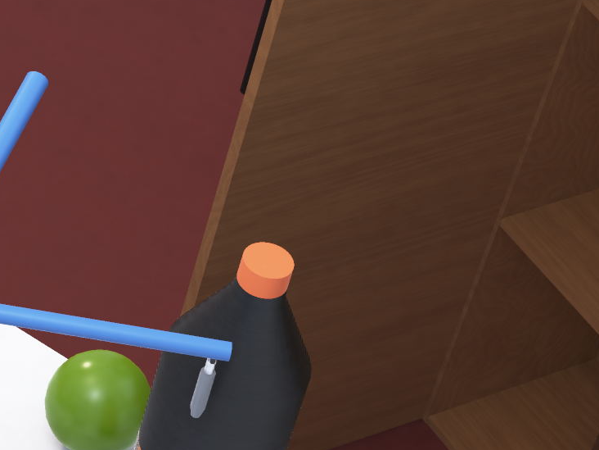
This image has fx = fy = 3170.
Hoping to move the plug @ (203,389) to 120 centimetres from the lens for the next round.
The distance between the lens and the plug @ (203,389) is 180 centimetres.
